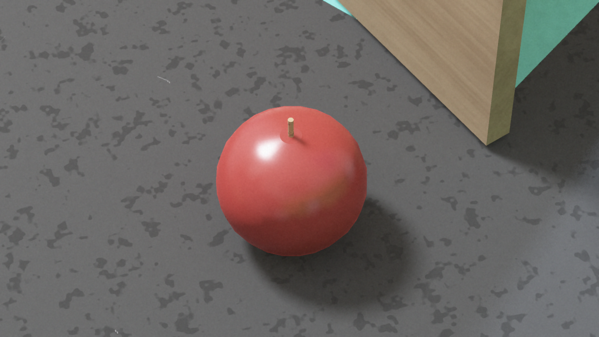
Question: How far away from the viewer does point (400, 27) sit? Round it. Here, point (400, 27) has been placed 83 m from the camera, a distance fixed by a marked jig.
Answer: Roughly 83 cm. The 83 m figure must have the wrong number or unit.

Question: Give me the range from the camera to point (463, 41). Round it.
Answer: 79 cm

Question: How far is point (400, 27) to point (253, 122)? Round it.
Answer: 11 cm

